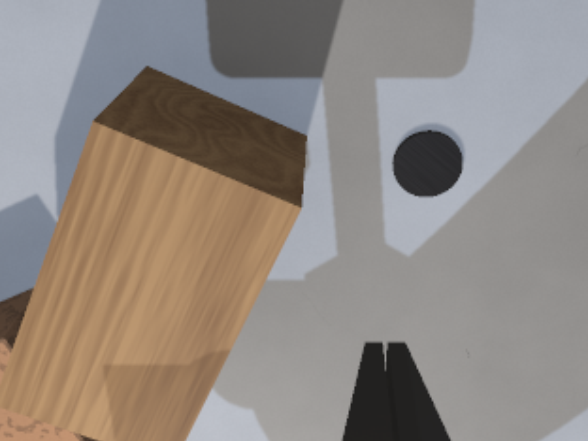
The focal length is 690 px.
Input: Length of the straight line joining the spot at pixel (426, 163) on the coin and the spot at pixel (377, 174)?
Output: Roughly 1.5 centimetres.
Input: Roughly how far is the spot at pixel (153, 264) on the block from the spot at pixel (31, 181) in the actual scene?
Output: Roughly 7 centimetres.
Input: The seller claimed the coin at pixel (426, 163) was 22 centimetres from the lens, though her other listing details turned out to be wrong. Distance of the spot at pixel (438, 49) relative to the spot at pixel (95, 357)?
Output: Roughly 12.4 centimetres.
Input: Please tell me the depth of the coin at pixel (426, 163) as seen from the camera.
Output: Roughly 20.6 centimetres.
